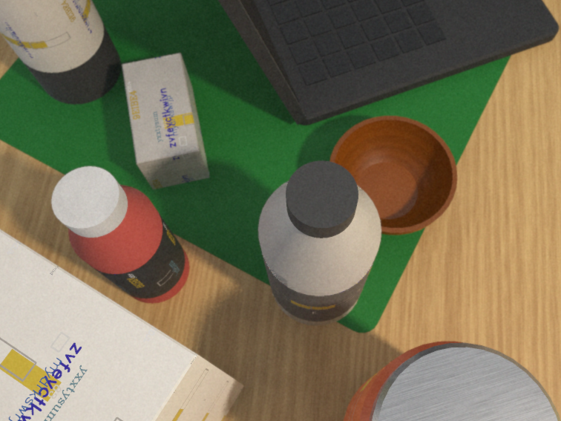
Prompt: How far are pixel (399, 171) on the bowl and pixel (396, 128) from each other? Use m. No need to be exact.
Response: About 0.03 meters apart.

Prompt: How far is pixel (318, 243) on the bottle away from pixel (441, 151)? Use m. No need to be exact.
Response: Roughly 0.16 meters in a straight line.

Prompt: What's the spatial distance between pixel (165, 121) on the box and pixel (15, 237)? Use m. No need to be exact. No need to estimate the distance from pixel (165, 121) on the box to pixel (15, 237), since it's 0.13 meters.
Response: I get 0.13 meters.

